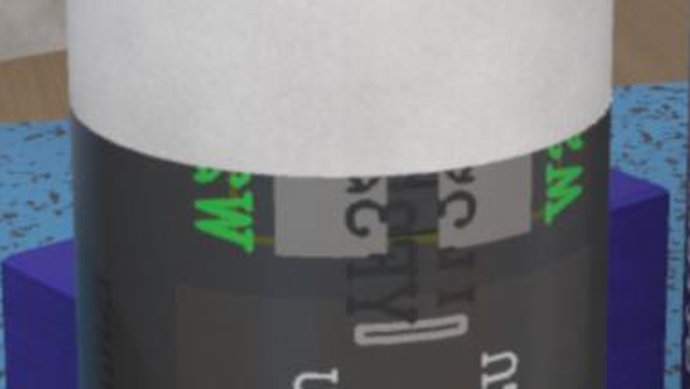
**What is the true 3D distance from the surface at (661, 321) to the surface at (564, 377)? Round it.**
21 centimeters

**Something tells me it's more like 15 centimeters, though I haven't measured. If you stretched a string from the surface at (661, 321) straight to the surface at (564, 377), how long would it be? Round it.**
21 centimeters

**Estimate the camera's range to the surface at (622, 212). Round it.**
61 centimeters

